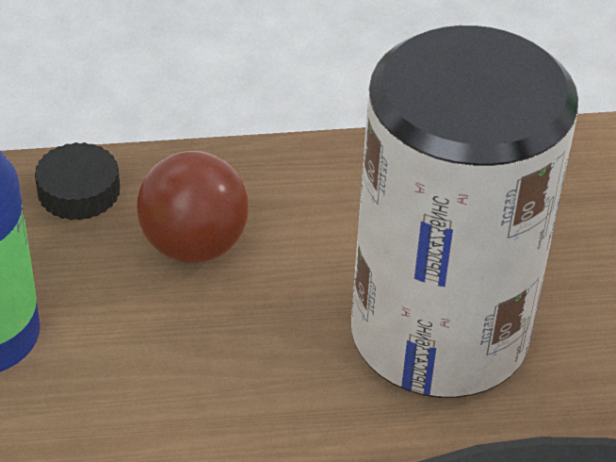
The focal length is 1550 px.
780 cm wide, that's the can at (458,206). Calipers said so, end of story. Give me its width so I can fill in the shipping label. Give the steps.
780 cm can't be right, so I'll go by the picture.
Depth ≈ 51.4 cm
Edges: (361, 192), (552, 230)
Apparent span = √((552 - 361)² + (230 - 192)²) = 195 px
Physical span = depth · apparent span / focal length = 51.4 · 195 / 1550 = 6.5 cm
